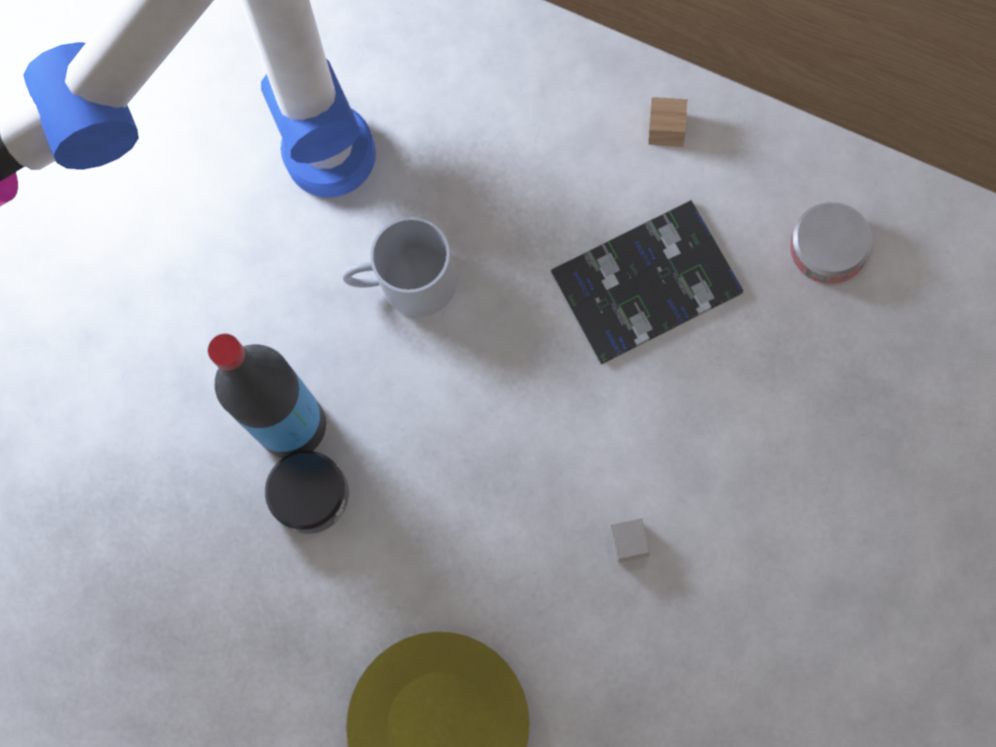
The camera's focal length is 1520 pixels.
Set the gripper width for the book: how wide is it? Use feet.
around 0.4 feet
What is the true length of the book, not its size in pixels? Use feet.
around 0.6 feet
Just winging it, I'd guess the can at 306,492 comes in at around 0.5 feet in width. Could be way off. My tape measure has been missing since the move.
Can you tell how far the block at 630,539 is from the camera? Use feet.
around 5.2 feet
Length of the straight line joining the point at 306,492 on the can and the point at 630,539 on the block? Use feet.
around 1.1 feet
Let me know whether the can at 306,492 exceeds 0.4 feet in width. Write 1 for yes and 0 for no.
0
